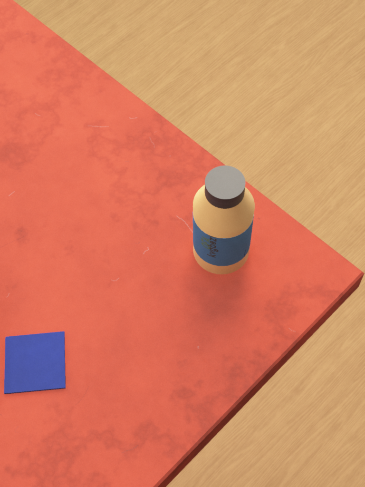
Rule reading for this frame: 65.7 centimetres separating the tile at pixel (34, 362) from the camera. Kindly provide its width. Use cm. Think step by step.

Distance = 65.7 cm (your figure)
Edge pixels: (5, 365), (64, 359)
Span in pixels = sqrt((64 - 5)**2 + (365 - 359)**2) = 59 px
Focal length ~ 750 px
True span = distance * span in pixels / focal length = 65.7 * 59 / 750 = 5.2 cm
